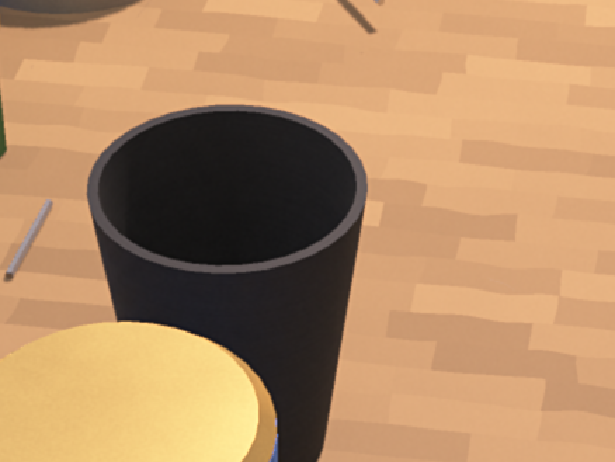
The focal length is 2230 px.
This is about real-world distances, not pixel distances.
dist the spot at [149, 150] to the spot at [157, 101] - 0.171 m.
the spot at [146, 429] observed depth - 0.502 m.
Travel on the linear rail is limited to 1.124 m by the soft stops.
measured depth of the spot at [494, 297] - 0.711 m.
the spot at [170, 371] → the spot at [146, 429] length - 0.02 m.
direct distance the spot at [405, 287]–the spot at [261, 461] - 0.223 m.
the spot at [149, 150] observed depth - 0.628 m.
